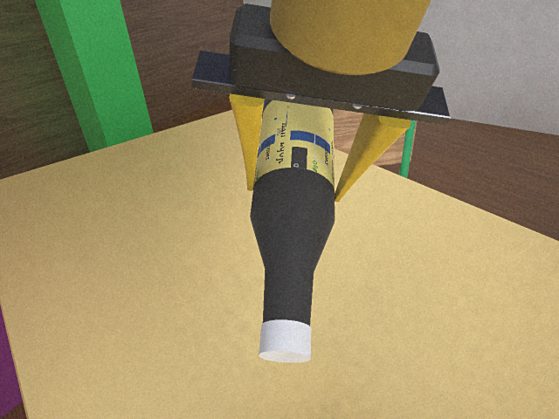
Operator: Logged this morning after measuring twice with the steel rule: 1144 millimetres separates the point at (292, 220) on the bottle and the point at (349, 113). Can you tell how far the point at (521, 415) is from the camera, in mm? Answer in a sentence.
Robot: Measured from the camera, the point at (521, 415) is 393mm away.
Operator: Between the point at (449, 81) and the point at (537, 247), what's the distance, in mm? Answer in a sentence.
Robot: A string stretched from the point at (449, 81) to the point at (537, 247) would measure 3163mm.
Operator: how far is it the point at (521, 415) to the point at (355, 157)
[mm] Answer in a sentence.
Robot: The Euclidean distance from the point at (521, 415) to the point at (355, 157) measures 339mm.
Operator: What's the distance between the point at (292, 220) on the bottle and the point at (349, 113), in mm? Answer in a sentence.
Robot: The vector from the point at (292, 220) on the bottle to the point at (349, 113) has a length of 1144mm.
